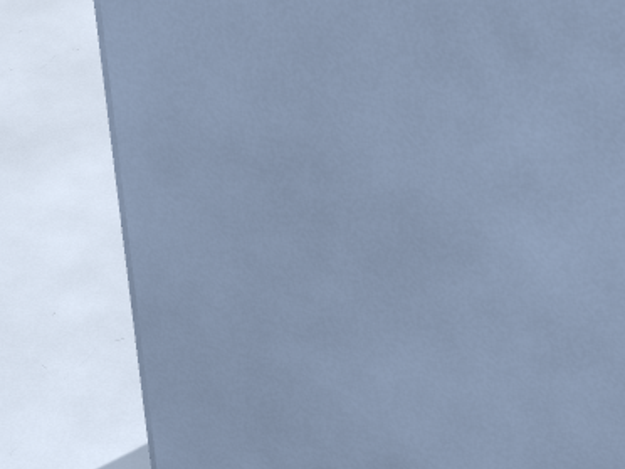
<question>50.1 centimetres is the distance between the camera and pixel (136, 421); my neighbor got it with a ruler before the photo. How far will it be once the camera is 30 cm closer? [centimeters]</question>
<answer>20.1 cm</answer>
